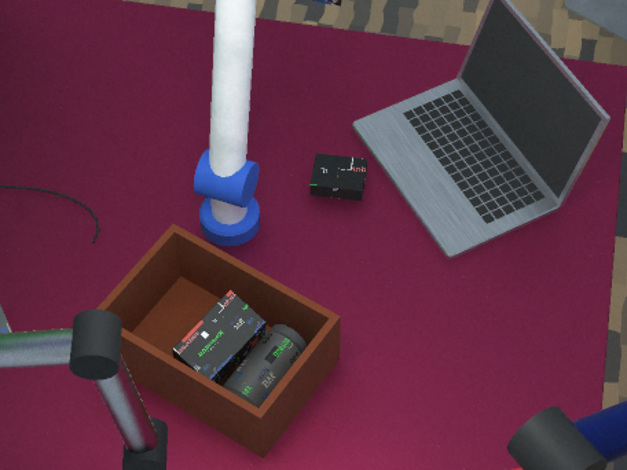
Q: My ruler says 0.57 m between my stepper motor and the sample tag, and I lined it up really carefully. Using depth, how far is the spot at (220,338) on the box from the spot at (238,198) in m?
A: Roughly 0.25 m in a straight line.
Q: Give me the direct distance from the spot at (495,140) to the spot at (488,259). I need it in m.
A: They're about 0.23 m apart.
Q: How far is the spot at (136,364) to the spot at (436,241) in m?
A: It comes to 0.52 m.
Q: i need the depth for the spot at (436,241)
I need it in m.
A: 2.29 m.
